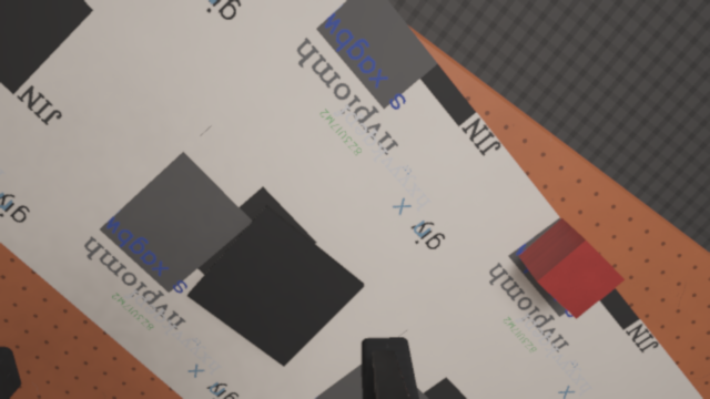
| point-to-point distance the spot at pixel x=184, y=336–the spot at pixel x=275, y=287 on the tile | 8 cm. |
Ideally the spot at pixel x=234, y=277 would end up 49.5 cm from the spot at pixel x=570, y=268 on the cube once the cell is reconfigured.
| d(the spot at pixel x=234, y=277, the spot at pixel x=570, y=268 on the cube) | 21.6 cm. |
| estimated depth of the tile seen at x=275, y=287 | 36.2 cm. |
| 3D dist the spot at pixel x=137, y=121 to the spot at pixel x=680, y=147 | 109.9 cm. |
